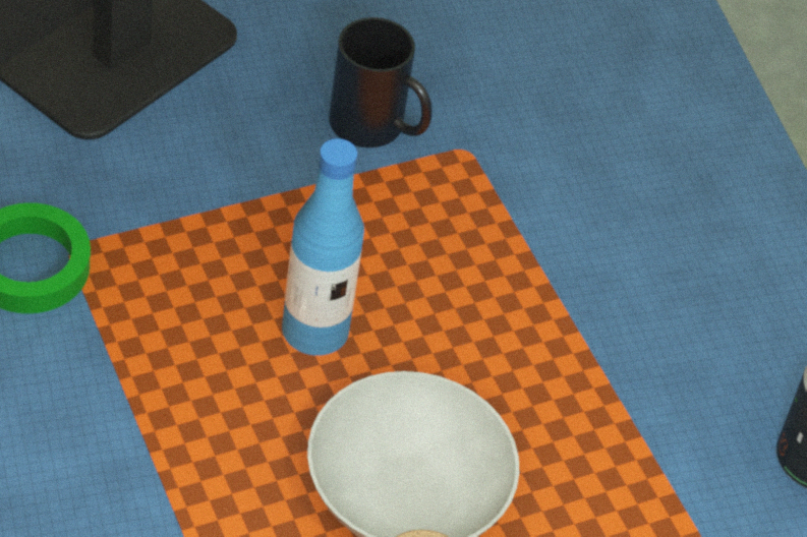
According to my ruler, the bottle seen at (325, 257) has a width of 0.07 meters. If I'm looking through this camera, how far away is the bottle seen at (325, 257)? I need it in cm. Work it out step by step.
Real span = 7.0 cm (from the question)
Endpoints: (291, 242), (360, 252)
Span in pixels = sqrt((360 - 291)^2 + (252 - 242)^2) = 70 px
Focal length: about 2240 px
Distance from the camera = focal length * real span / span in pixels = 2240 * 7.0 / 70 = 224.0 cm
